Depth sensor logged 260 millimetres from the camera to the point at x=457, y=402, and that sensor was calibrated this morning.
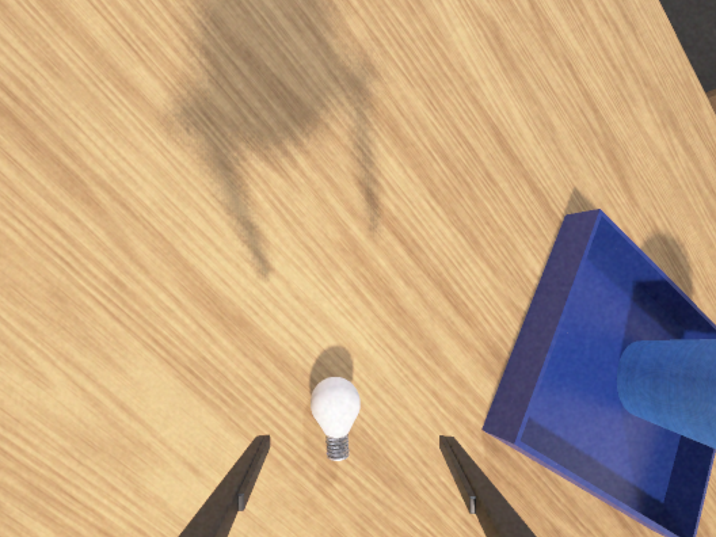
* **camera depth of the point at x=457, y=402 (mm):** 260
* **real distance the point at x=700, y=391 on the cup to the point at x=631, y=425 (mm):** 76
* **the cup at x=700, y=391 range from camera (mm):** 278
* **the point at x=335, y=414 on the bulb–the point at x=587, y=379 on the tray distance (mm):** 224
